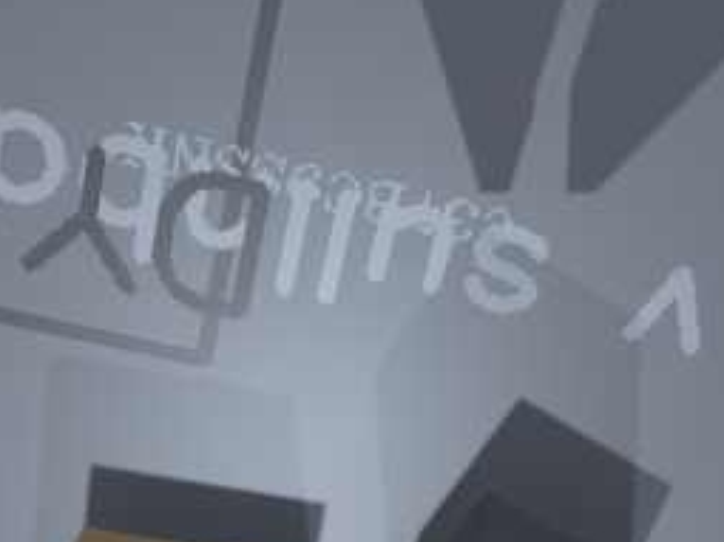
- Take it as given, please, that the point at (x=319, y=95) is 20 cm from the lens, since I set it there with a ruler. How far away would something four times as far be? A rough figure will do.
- It works out to 80 cm.
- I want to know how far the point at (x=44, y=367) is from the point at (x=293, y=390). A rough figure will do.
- 4 cm
